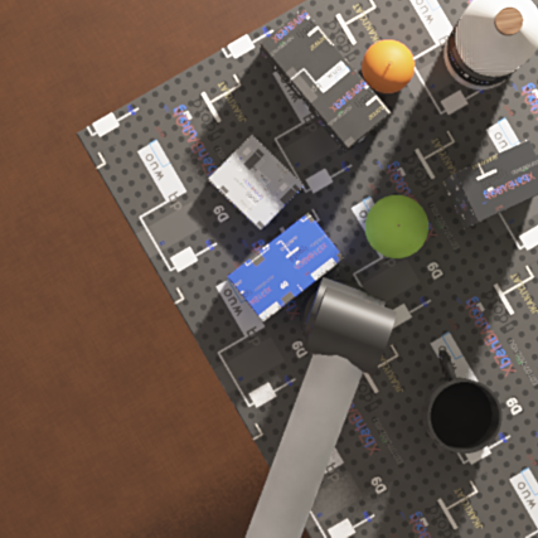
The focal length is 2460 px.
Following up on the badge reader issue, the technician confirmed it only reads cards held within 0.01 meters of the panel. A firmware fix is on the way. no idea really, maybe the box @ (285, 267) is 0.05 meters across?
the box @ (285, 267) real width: 0.06 meters
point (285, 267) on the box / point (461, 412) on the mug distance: 0.28 meters
